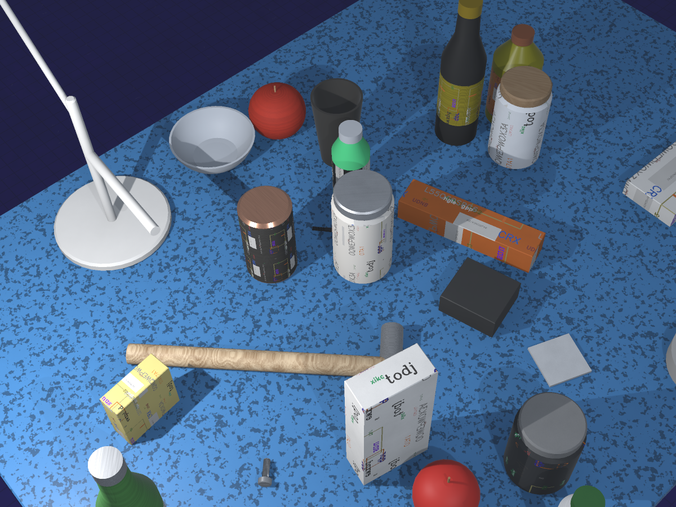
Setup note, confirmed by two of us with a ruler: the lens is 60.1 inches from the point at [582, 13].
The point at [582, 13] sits 60.1 inches from the camera.
